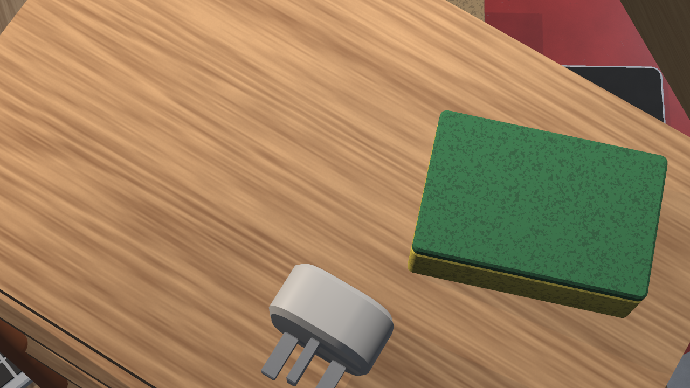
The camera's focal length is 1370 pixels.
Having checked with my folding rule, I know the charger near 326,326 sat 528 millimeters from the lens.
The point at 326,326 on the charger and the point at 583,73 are 774 millimeters apart.
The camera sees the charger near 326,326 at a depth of 528 millimeters.
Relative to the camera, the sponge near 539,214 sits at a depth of 551 millimeters.
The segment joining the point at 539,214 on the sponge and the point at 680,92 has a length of 1432 millimeters.
